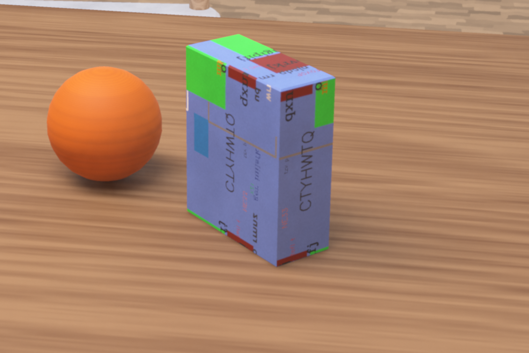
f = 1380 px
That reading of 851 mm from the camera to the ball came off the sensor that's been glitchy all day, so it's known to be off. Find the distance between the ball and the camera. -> approximately 655 mm
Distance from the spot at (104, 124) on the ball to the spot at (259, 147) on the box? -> approximately 96 mm
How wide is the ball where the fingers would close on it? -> approximately 56 mm
